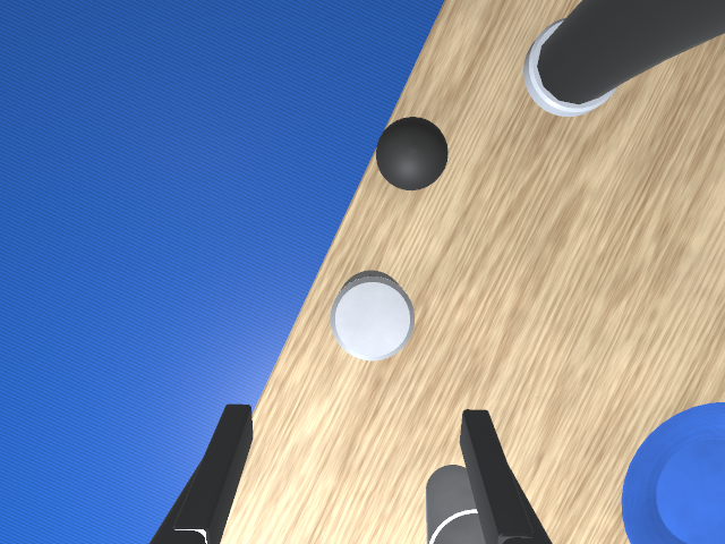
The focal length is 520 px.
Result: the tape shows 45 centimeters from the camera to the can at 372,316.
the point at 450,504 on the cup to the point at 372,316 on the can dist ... 20 centimeters
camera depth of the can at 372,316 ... 45 centimeters
